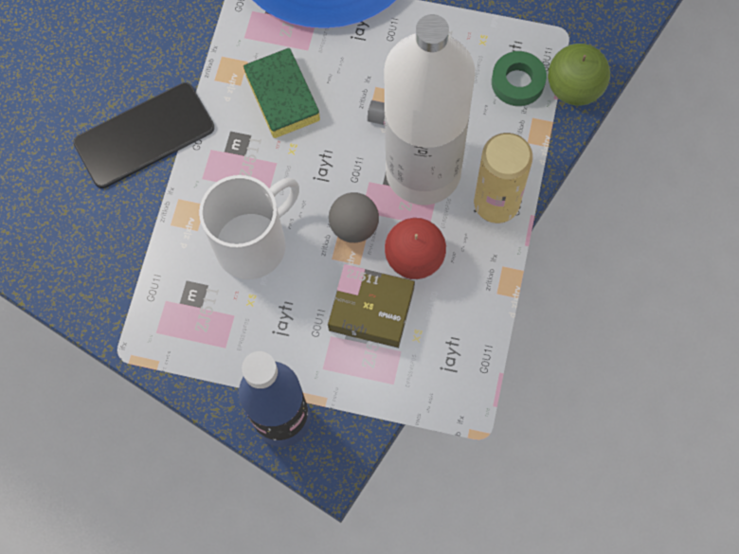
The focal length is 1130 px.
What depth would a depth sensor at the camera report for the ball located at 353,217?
About 123.8 cm.
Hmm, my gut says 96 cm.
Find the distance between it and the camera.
About 123.8 cm.
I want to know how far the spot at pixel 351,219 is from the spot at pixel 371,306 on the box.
About 9.8 cm.
